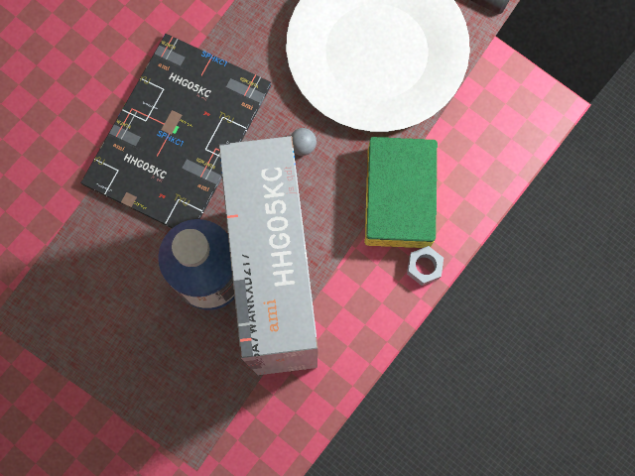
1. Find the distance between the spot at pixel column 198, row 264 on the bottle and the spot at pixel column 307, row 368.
0.172 m
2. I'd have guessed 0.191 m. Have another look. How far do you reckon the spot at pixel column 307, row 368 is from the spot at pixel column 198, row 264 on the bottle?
0.172 m
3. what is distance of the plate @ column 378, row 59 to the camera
0.926 m
